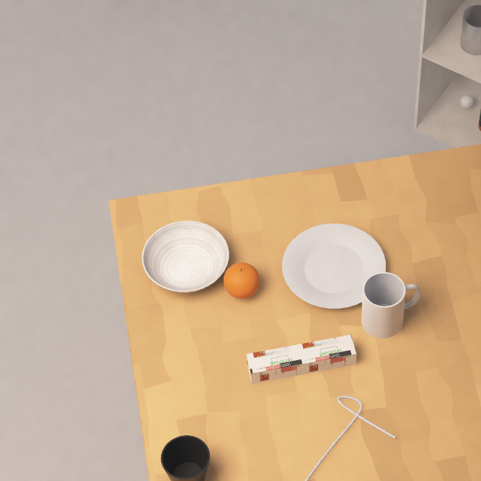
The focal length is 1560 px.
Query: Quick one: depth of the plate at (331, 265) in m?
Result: 3.09m
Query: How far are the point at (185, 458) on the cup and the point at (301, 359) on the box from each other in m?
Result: 0.29m
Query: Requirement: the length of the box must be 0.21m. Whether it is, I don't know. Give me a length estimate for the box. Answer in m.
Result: 0.2m
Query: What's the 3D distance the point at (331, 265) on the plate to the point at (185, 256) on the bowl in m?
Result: 0.29m
